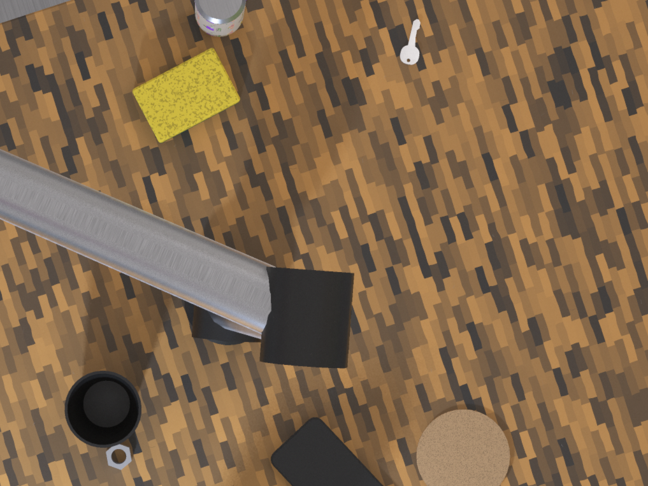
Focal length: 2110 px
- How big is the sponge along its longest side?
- About 10 cm.
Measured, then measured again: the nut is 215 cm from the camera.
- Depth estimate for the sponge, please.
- 214 cm from the camera.
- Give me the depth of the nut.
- 215 cm, as you mentioned.
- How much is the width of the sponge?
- 6 cm wide.
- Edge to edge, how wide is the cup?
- 8 cm
